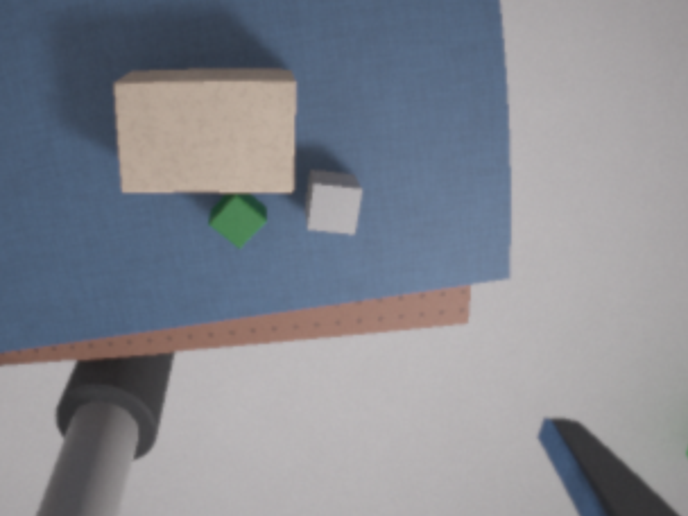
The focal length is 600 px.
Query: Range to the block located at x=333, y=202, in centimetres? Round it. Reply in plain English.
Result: About 38 cm.
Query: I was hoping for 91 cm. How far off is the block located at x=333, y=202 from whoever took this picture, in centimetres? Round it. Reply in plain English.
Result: About 38 cm.
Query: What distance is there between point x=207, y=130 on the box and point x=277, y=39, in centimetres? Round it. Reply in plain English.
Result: Close to 8 cm.
